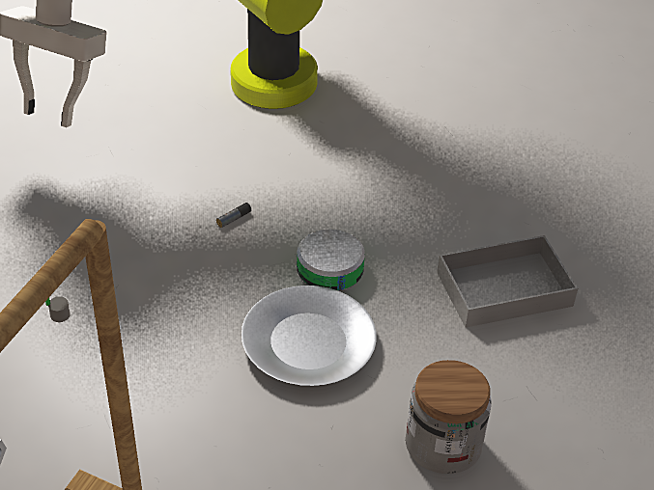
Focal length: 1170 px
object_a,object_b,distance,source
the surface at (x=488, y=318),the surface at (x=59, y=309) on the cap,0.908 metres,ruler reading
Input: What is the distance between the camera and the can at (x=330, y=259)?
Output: 1.979 metres.
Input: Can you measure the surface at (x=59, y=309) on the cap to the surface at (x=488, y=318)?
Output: The stated value is 0.908 metres.
